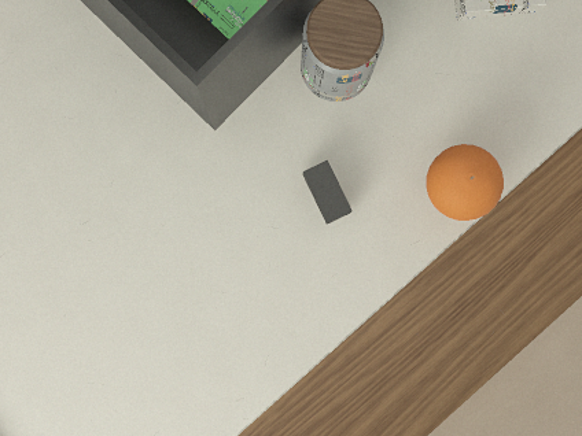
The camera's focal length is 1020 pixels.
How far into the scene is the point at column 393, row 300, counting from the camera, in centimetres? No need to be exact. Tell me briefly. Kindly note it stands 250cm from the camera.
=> 250cm from the camera.
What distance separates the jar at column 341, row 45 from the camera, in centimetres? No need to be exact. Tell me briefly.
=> Depth: 124cm.
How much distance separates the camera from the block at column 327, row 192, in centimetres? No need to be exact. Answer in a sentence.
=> It's 140cm away.
